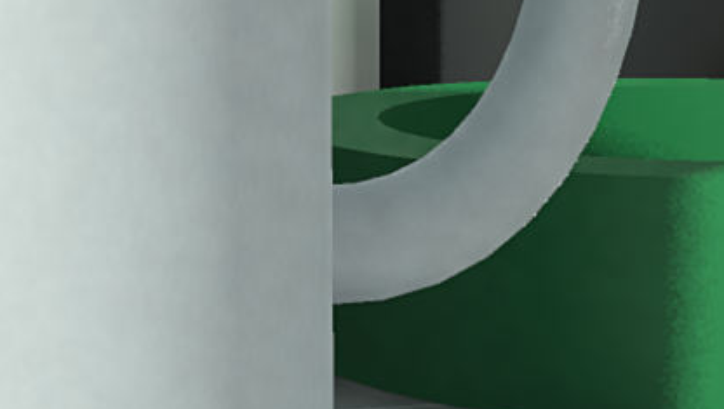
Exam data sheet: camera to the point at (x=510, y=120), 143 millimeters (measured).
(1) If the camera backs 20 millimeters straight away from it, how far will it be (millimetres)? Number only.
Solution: 163
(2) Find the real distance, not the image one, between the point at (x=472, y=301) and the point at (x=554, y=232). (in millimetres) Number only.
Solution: 10
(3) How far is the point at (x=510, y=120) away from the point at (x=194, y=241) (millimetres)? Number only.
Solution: 45
